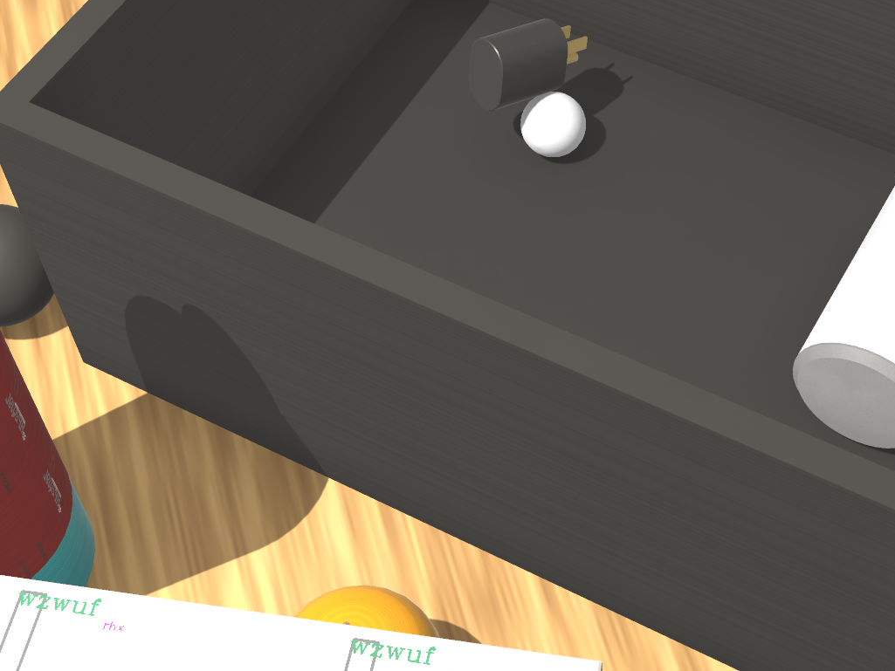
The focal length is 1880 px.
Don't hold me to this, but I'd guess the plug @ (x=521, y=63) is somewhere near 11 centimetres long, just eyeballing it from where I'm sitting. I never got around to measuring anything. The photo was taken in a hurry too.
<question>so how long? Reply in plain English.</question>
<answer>The true length of the plug @ (x=521, y=63), not its pixel size, is 6.3 centimetres.</answer>
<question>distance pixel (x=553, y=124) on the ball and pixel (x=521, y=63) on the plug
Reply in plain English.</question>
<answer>The Euclidean distance from pixel (x=553, y=124) on the ball to pixel (x=521, y=63) on the plug measures 3.6 centimetres.</answer>
